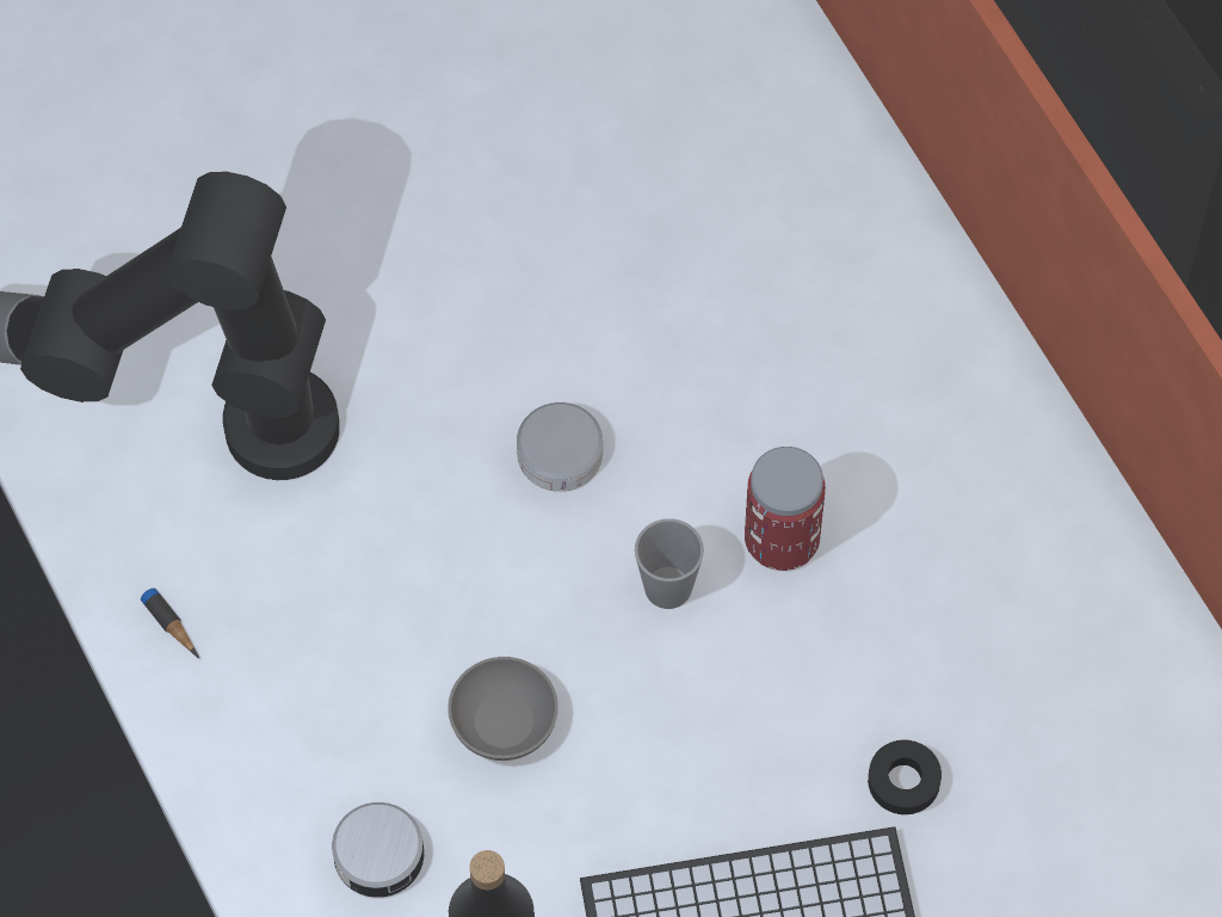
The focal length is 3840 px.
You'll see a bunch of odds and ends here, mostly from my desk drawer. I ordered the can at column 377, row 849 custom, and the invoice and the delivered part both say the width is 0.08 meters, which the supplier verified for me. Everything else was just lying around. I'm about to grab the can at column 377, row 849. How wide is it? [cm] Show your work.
Real span ≈ 8.0 cm (your figure)
So the width is 8.0 cm.
